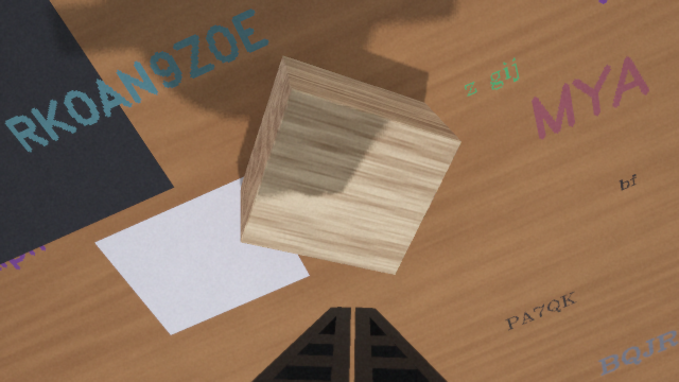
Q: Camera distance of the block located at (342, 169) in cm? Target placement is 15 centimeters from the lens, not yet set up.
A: 15.8 centimeters
